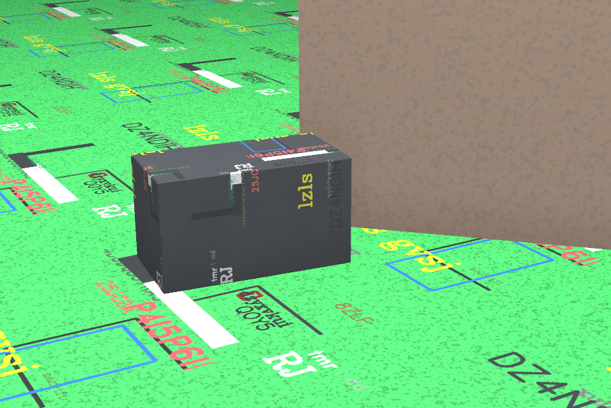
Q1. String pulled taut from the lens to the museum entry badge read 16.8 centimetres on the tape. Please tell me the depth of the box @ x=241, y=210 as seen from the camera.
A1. The depth is 65.3 centimetres.

